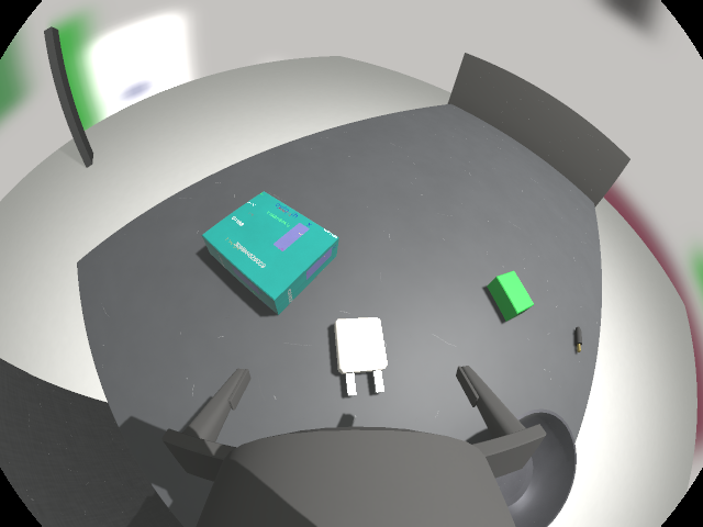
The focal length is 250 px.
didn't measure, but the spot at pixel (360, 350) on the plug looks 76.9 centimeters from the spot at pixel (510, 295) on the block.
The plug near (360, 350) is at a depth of 19 centimeters.
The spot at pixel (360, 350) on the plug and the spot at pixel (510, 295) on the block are 16.9 centimeters apart.
